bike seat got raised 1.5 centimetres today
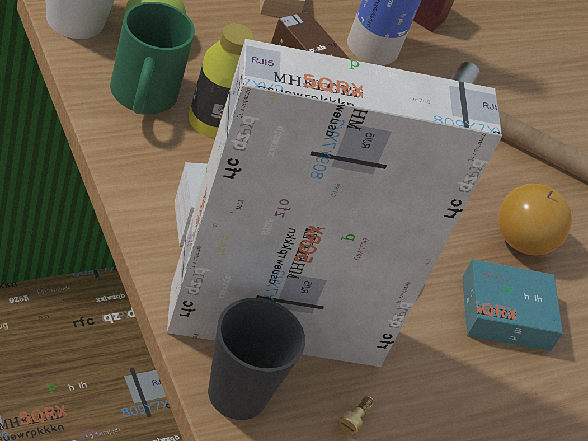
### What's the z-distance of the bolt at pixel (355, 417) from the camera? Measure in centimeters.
112.1 centimeters

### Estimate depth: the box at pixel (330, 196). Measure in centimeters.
102.1 centimeters

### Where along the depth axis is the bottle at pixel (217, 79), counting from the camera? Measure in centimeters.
127.1 centimeters

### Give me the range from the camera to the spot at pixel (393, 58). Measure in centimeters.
146.9 centimeters

